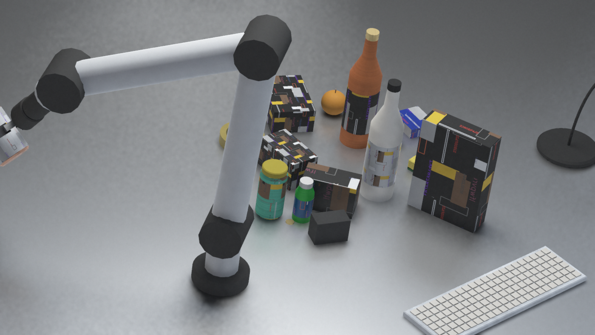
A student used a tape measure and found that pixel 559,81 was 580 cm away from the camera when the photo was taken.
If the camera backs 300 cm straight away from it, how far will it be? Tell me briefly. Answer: It works out to 880 cm.
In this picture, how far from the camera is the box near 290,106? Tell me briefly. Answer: The camera sees the box near 290,106 at a depth of 546 cm.
